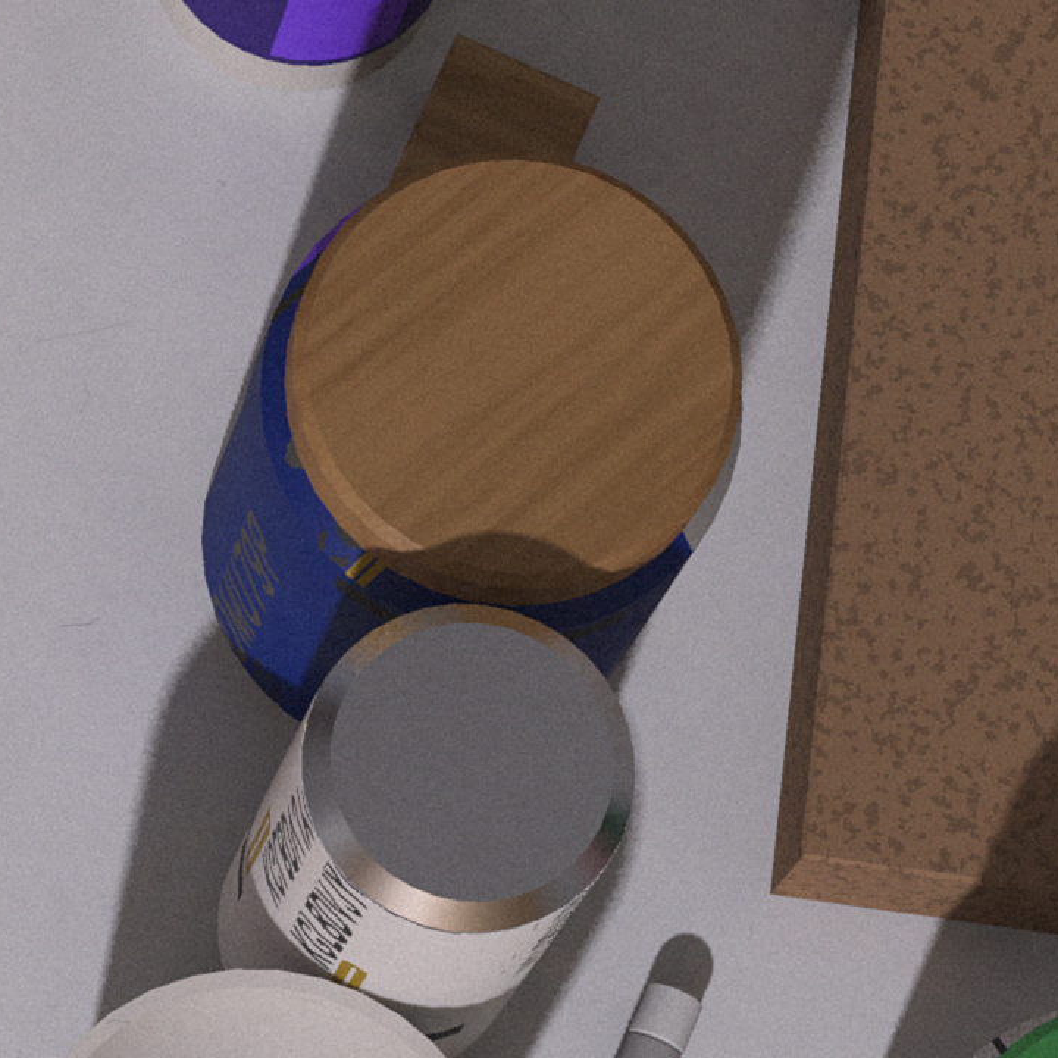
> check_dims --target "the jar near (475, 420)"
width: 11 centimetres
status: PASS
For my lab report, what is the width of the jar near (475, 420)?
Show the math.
Real span ≈ 11.0 cm (your figure)
Answer: 11.0 cm
